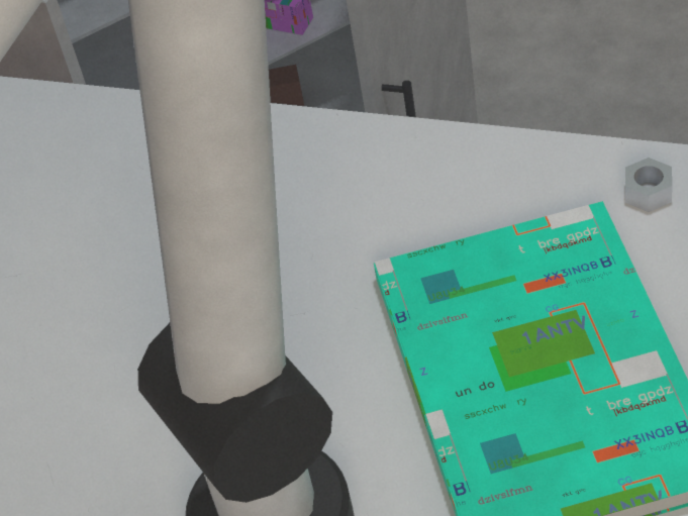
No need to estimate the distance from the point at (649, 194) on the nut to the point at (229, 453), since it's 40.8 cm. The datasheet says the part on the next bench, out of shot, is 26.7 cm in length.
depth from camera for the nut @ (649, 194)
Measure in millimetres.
1130mm.

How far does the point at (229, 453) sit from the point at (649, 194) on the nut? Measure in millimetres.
408mm.

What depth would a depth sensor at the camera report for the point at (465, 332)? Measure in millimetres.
1071mm.

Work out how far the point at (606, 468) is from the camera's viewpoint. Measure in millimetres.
987mm.

